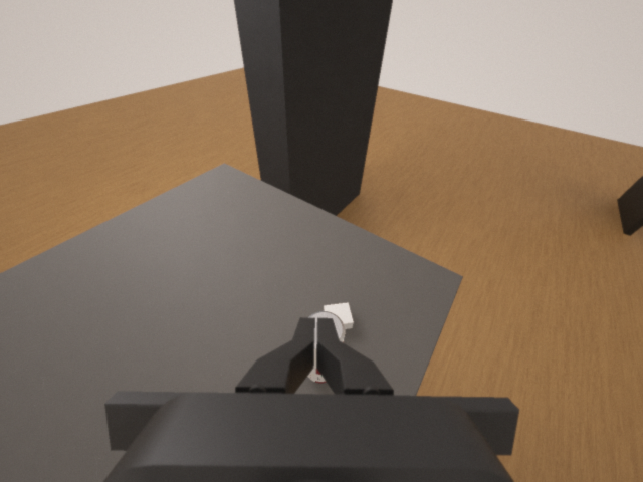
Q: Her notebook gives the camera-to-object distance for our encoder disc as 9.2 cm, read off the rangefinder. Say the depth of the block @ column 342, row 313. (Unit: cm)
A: 46.3
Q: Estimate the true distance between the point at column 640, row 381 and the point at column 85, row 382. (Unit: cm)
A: 211
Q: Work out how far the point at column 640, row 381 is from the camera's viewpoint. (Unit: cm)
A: 123.5
